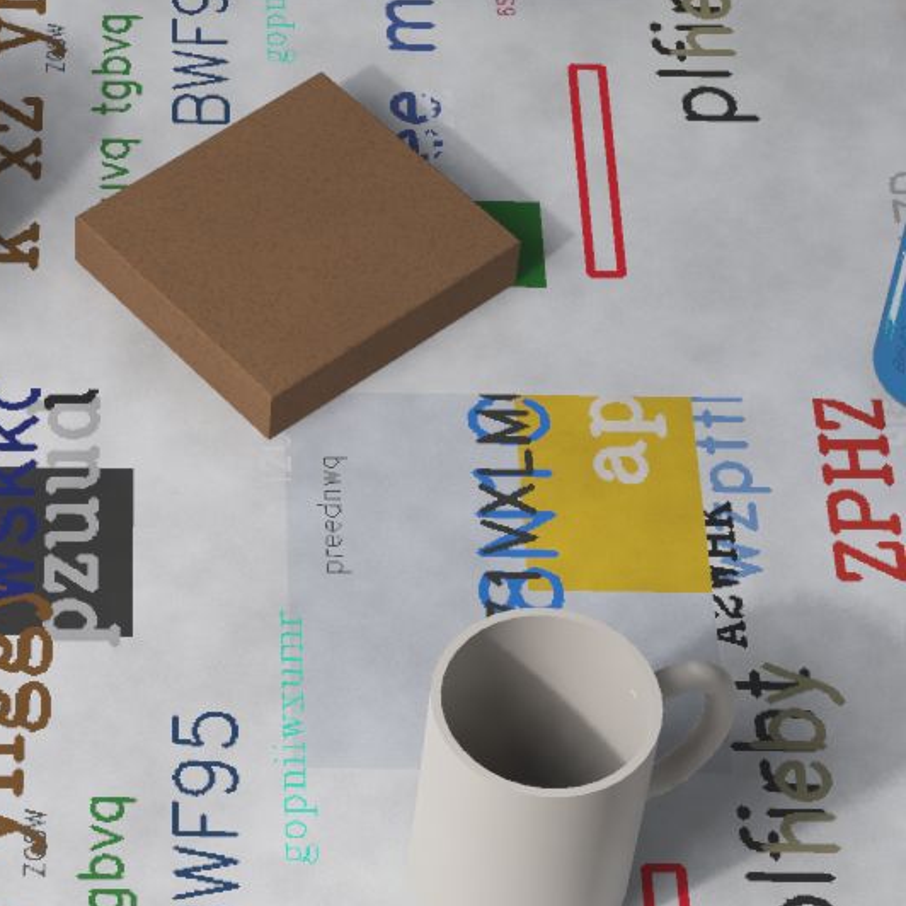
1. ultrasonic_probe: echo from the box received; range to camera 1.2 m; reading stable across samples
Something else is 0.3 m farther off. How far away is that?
1.5 m
